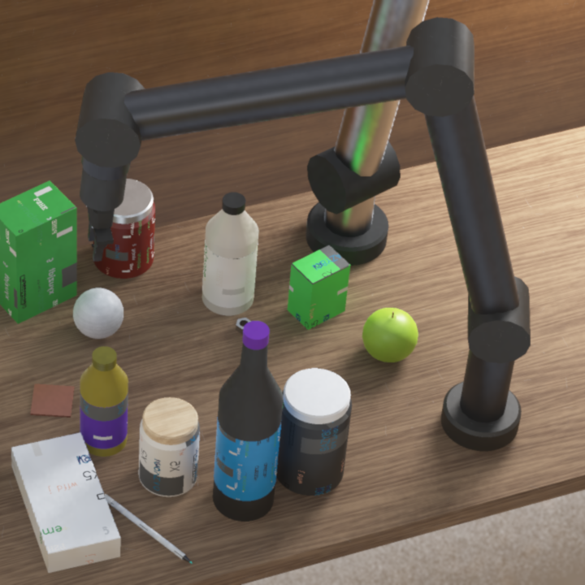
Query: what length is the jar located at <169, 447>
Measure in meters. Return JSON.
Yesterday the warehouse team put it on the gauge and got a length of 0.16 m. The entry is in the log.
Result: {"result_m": 0.16}
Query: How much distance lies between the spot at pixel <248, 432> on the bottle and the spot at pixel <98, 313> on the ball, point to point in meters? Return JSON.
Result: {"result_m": 0.46}
